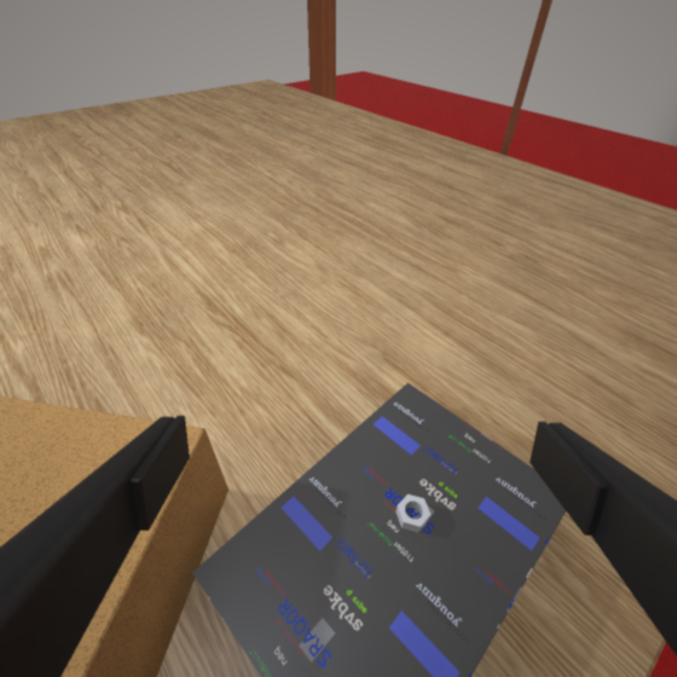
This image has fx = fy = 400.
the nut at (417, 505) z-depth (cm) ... 22.6
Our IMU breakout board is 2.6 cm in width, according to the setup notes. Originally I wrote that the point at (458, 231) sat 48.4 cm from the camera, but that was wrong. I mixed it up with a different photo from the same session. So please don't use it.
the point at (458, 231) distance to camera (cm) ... 52.1
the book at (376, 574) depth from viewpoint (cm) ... 20.5
